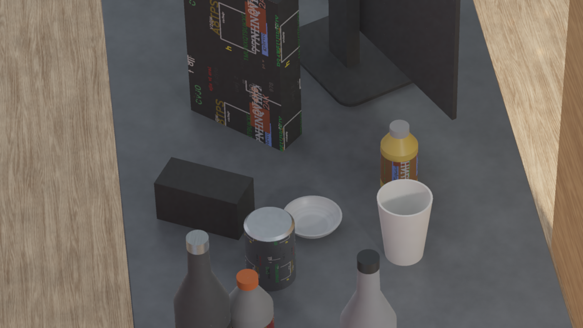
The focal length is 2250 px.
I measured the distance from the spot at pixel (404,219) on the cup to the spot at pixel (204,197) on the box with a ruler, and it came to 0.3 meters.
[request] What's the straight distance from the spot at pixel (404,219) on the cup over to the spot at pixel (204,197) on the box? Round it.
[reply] 0.3 meters
